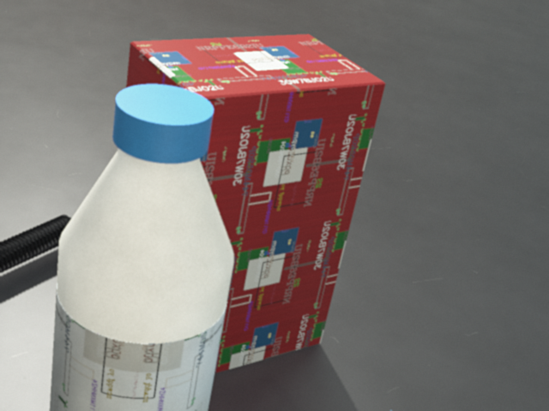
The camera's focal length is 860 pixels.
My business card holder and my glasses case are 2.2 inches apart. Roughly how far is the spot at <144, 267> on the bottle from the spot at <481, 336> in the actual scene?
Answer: about 11.1 inches
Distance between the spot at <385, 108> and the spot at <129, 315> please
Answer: about 21.2 inches
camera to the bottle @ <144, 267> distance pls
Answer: about 10.4 inches
